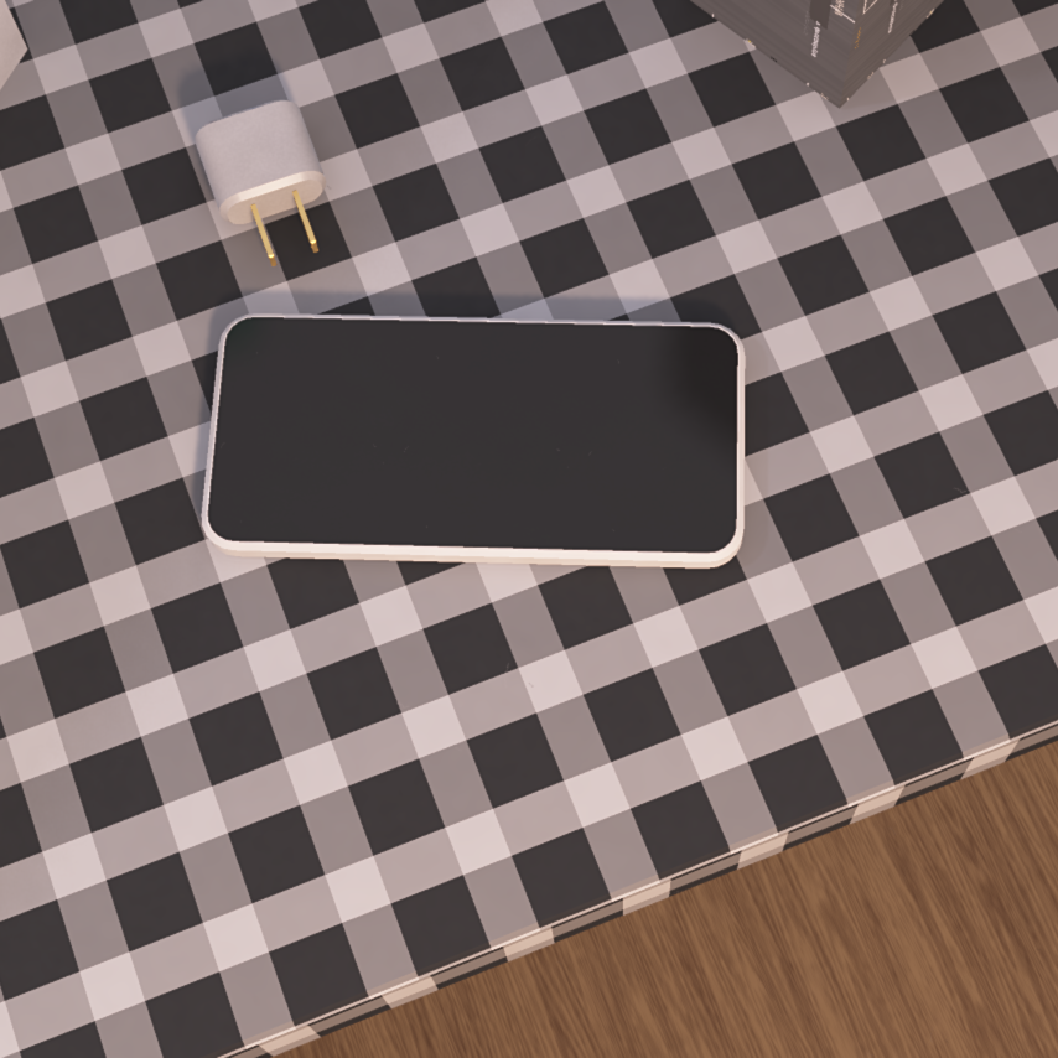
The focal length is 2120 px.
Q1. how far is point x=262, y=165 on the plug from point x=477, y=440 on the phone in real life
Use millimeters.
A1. 105mm

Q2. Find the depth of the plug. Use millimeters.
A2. 611mm

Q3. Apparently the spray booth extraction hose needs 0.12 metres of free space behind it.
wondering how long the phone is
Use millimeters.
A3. 149mm

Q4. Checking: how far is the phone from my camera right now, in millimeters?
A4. 589mm

